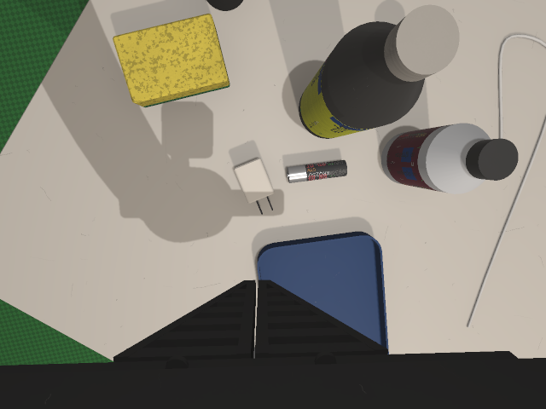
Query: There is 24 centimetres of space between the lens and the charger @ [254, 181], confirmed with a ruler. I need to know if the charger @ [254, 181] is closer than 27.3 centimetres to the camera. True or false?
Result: true
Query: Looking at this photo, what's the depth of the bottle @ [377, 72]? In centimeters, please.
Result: That's 12.1 centimetres.
